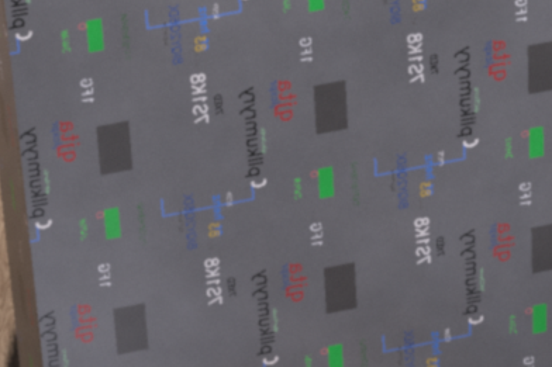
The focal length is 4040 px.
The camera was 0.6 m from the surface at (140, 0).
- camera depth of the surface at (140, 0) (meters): 0.6
